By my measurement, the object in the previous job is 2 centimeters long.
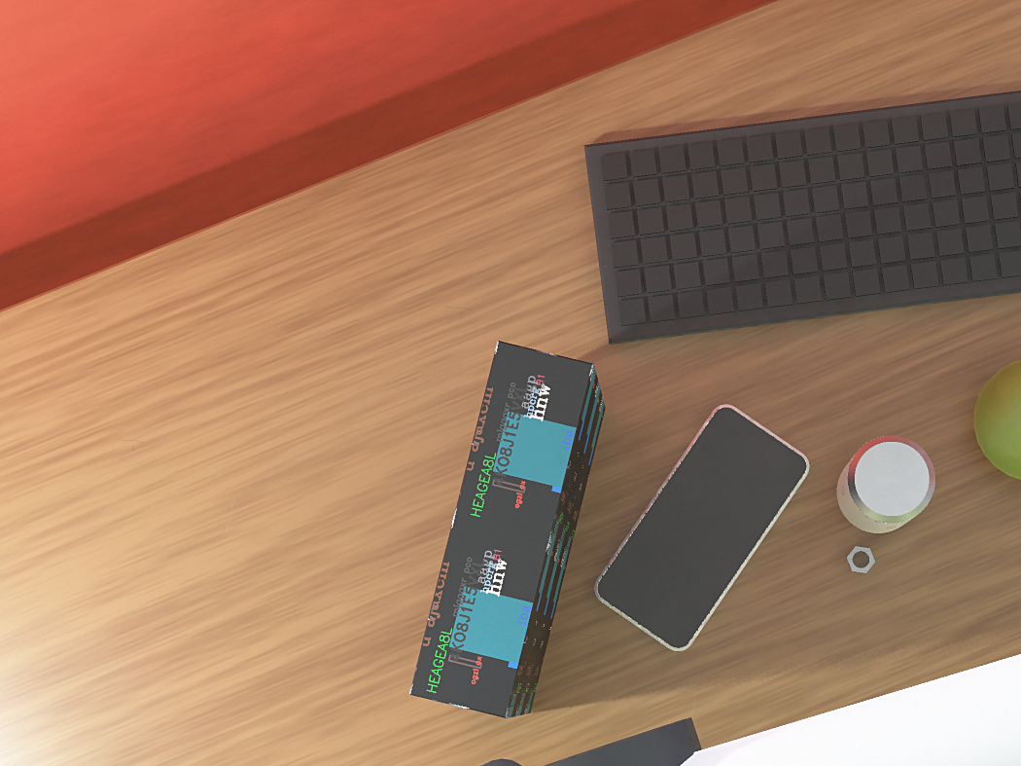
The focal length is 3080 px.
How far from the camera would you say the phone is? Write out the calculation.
Real size ≈ 15.1 cm
Opposite edges: (635, 625), (767, 430)
Apparent size = √((767 - 635)² + (625 - 430)²) = 235 px
Depth = focal length · real size / apparent size = 3080 · 15.1 / 235 = 197.9 cm
